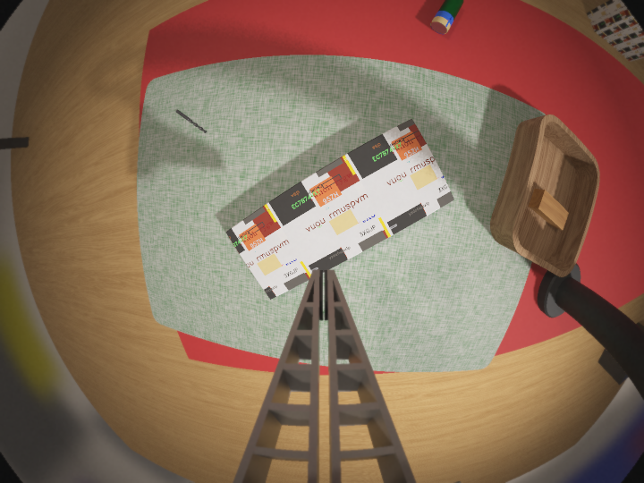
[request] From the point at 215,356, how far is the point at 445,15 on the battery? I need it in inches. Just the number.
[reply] 21.6
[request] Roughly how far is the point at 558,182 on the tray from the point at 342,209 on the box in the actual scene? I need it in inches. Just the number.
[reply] 11.6
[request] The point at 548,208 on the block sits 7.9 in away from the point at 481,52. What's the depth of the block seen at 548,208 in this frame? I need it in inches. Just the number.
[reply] 7.4
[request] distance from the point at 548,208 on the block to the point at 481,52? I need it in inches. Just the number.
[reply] 7.9
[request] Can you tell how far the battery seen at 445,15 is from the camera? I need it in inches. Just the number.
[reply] 6
